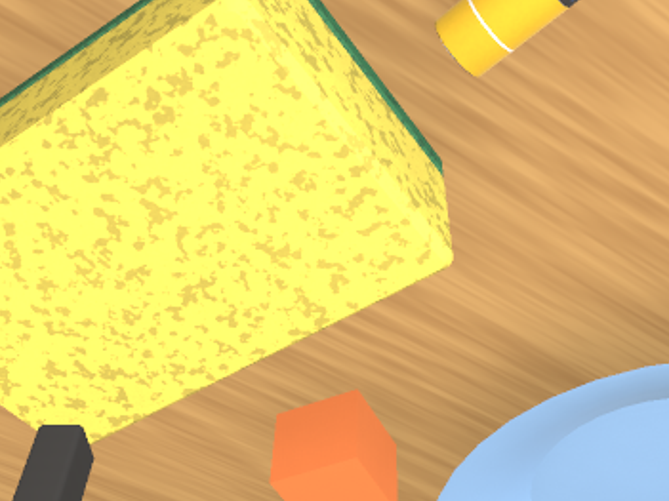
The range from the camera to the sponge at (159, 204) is 168 mm.
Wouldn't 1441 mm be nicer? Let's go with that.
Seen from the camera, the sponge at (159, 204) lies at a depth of 168 mm.
